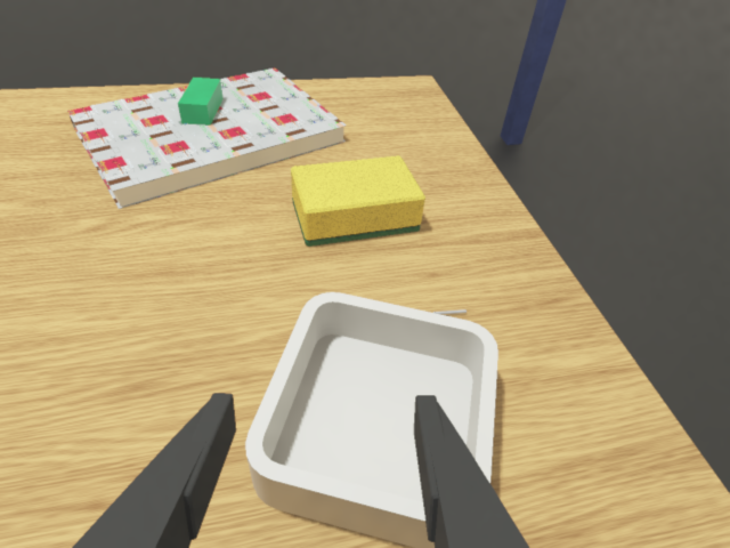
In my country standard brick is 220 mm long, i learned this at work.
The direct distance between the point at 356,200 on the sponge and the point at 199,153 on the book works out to 164 mm.
